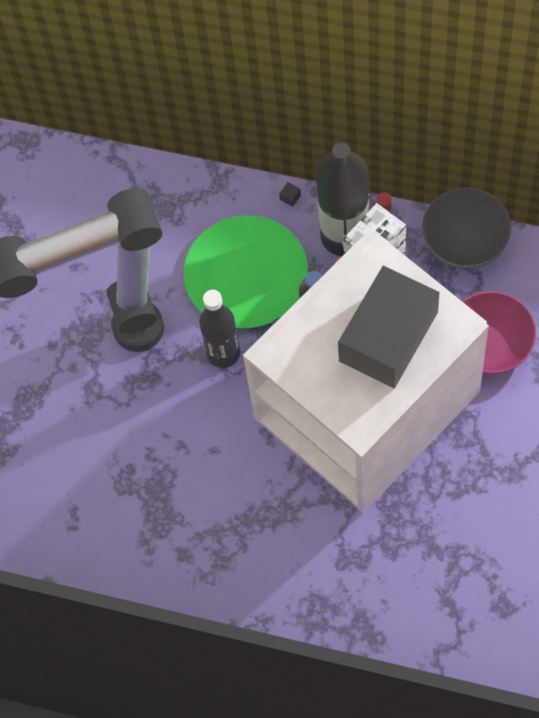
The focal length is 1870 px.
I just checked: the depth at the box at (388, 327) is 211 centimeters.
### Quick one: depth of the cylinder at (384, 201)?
About 244 centimeters.

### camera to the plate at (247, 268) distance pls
About 244 centimeters.

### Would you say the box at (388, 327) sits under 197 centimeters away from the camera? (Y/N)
N.

